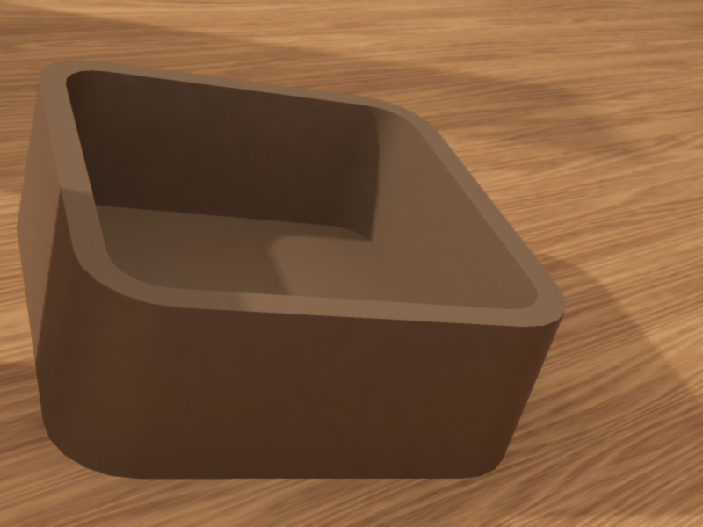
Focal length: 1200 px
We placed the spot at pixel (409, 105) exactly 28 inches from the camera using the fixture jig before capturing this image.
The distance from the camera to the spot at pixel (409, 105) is 28 inches.
